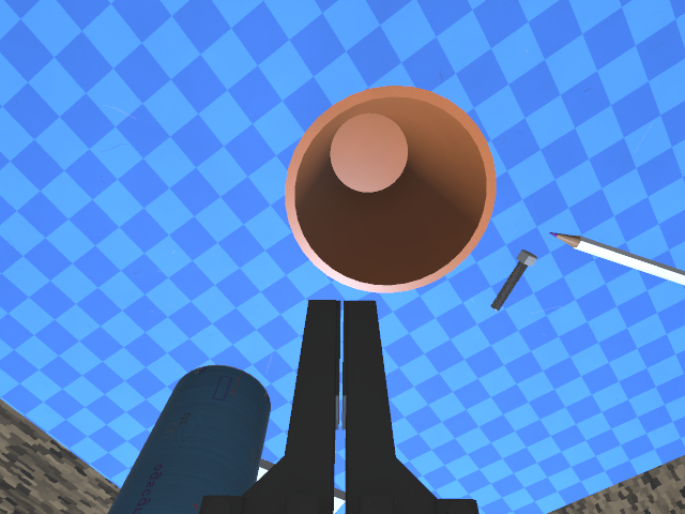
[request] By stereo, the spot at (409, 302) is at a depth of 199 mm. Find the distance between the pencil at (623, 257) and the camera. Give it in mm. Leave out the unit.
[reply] 185
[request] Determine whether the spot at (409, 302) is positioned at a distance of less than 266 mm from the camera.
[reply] yep
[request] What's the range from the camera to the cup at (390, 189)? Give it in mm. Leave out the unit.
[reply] 170
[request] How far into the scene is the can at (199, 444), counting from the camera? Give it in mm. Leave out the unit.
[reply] 163
